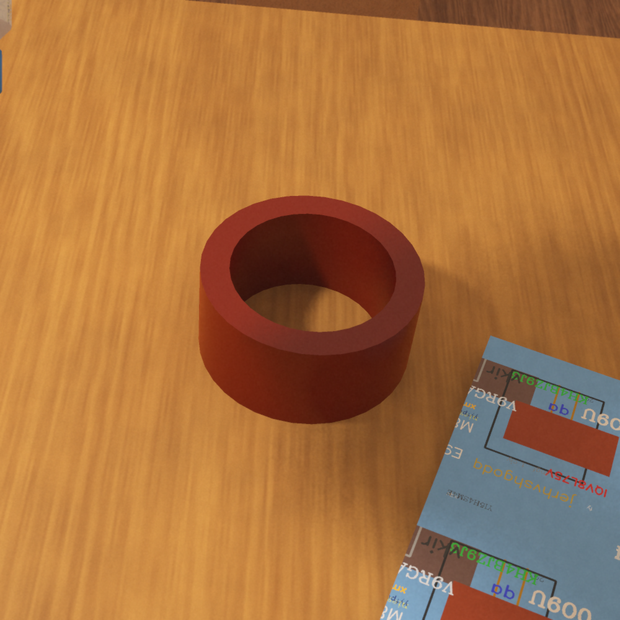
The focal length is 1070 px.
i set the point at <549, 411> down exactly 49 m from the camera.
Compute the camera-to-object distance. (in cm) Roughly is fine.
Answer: That 49 m doesn't fit this picture. I'd estimate 49 cm.
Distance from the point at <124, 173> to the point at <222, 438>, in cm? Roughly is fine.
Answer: 19 cm
